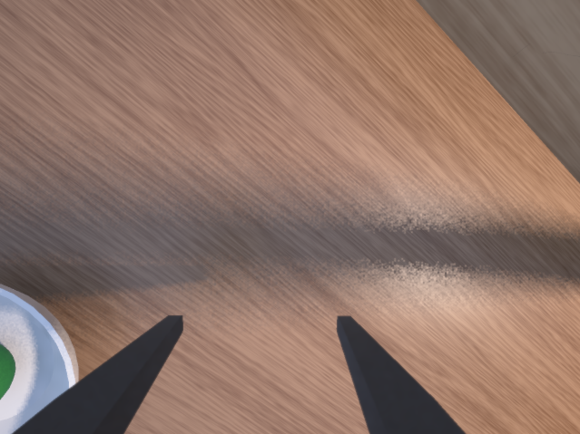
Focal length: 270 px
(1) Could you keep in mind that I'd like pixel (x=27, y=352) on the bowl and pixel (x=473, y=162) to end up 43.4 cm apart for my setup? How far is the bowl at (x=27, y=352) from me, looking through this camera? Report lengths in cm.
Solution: 16.1 centimetres
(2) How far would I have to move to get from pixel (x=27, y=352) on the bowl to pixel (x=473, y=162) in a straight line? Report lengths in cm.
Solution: 35.5 centimetres
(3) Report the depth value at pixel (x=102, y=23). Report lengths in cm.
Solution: 17.6 centimetres
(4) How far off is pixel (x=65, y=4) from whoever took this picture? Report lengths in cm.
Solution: 17.2 centimetres
